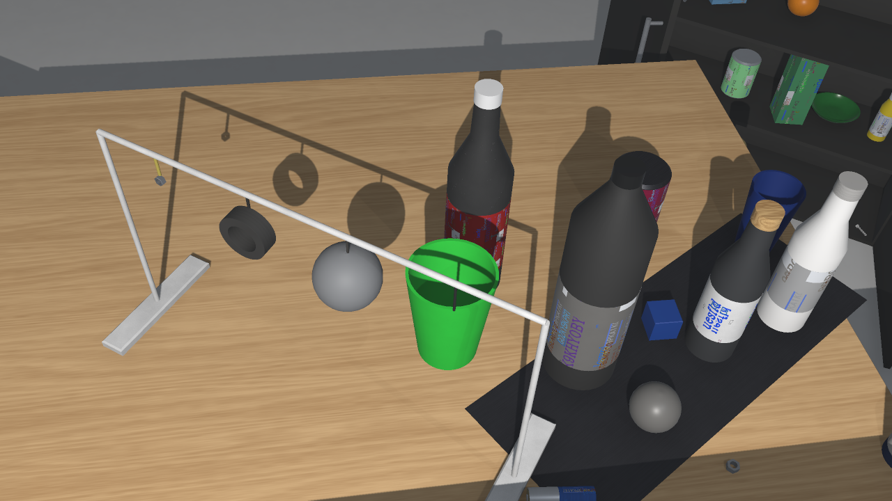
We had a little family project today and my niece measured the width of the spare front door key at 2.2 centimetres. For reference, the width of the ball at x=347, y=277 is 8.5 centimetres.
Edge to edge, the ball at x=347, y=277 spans 8.5 centimetres.
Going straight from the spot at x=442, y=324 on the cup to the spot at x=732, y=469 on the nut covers 50.9 centimetres.
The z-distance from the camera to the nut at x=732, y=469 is 119.6 centimetres.
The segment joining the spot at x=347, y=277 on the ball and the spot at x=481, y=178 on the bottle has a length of 30.9 centimetres.
